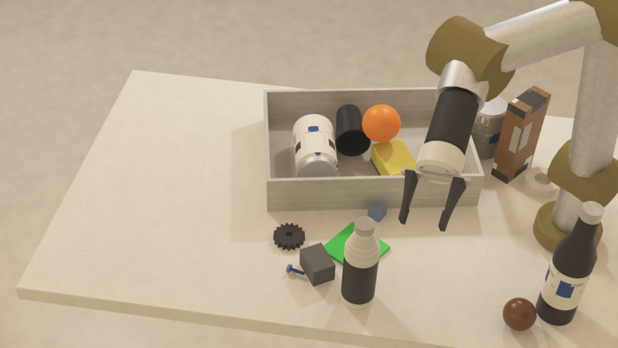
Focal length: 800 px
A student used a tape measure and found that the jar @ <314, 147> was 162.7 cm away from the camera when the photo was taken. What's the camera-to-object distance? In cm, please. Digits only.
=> 162.7
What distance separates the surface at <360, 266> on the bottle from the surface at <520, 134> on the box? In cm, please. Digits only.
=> 47.6
